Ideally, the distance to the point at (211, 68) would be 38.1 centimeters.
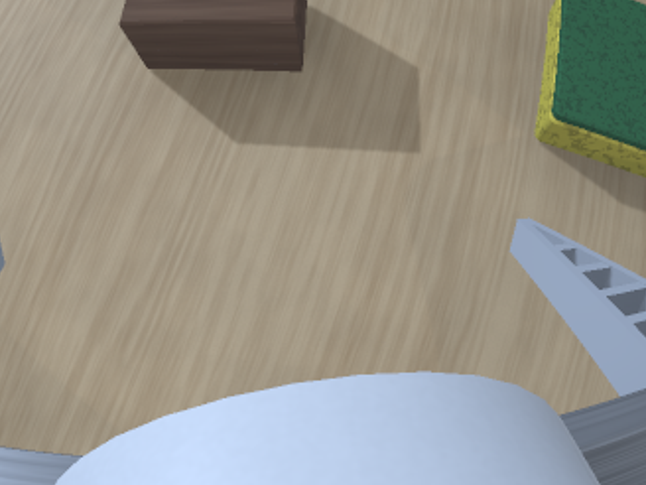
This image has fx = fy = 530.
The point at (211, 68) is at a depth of 23.4 centimeters.
